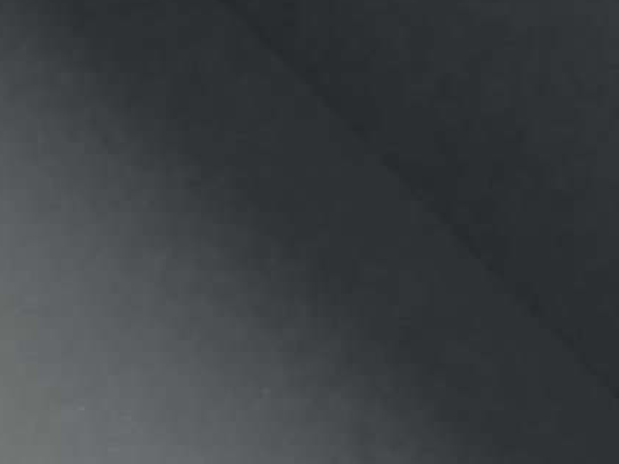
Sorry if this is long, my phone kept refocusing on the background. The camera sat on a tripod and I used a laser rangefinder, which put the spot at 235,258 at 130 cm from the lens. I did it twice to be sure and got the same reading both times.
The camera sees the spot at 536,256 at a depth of 127.5 cm.
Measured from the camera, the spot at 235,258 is 130 cm away.
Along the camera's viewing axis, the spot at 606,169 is 123.2 cm out.
